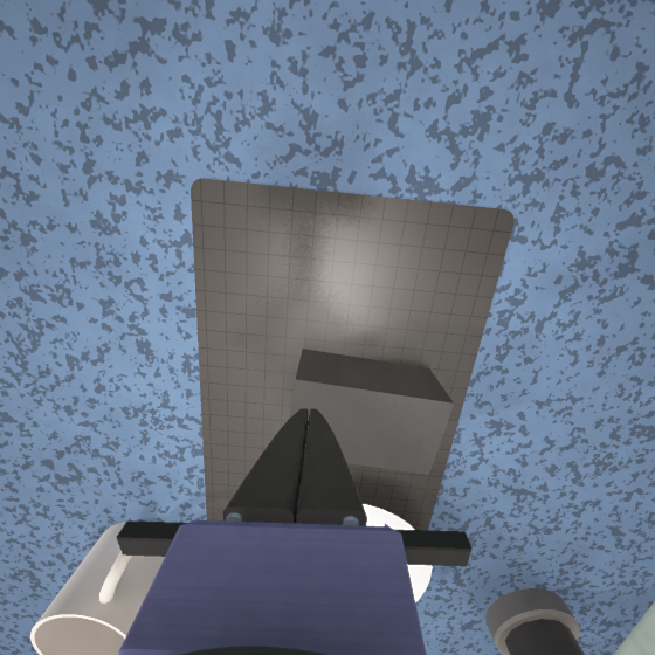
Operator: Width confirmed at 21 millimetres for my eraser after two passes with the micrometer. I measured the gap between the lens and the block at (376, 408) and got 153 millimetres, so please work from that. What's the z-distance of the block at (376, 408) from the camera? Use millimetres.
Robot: 153 millimetres.
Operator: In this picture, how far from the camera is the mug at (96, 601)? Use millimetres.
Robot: 188 millimetres.
